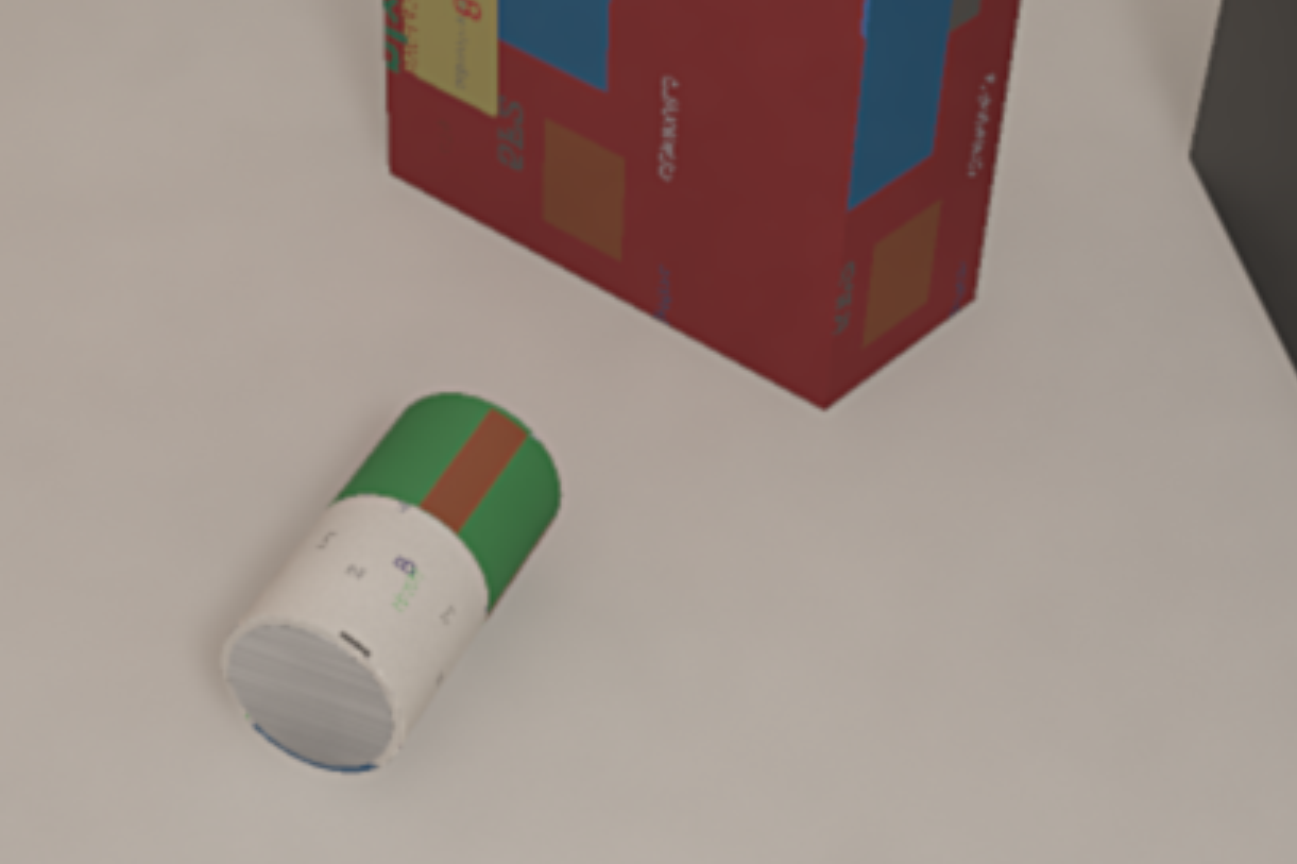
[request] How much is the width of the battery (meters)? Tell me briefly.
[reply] Around 0.025 m, I'd say.
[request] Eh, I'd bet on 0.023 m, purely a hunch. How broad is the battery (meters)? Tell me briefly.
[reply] 0.025 m or so.
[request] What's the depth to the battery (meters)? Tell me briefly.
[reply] Maybe 0.34 m.
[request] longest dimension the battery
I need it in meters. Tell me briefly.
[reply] around 0.055 m
